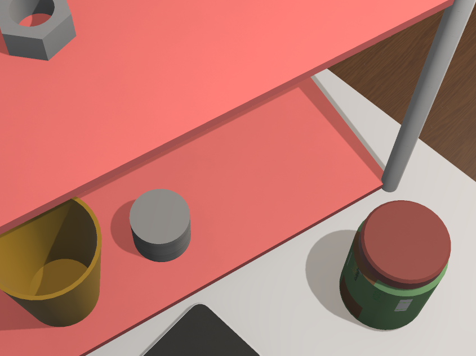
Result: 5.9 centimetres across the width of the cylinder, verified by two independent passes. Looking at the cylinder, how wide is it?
The width across the cylinder works out to 5.9 centimetres.
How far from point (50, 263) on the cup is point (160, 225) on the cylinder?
The segment joining point (160, 225) on the cylinder and point (50, 263) on the cup has a length of 12.5 centimetres.
